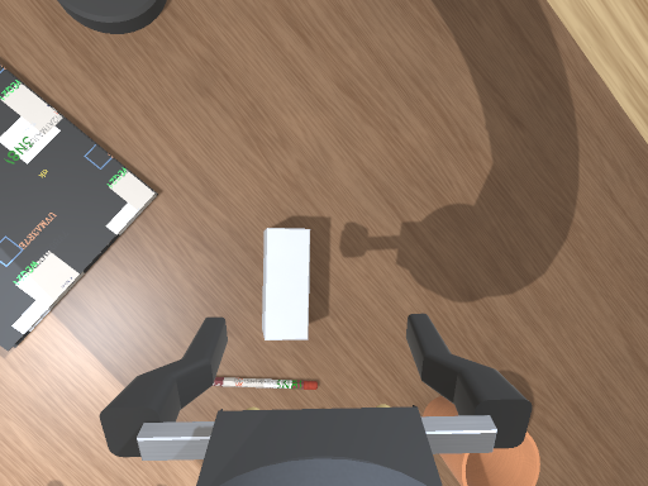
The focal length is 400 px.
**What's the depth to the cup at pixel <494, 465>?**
330 mm.

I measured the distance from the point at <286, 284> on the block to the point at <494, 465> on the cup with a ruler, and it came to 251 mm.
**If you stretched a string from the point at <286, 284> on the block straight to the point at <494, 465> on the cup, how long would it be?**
251 mm.

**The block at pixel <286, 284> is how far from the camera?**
325 mm.

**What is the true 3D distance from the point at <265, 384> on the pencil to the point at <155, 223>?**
178 mm.

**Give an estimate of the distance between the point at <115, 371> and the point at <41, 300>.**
85 mm.

